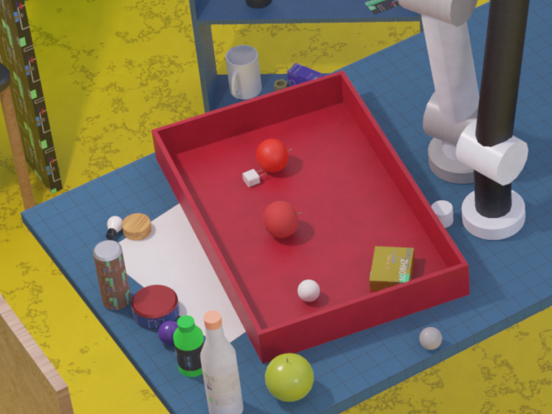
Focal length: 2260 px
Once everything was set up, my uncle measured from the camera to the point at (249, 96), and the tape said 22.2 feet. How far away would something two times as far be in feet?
44.4 feet

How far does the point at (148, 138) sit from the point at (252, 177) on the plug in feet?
5.4 feet

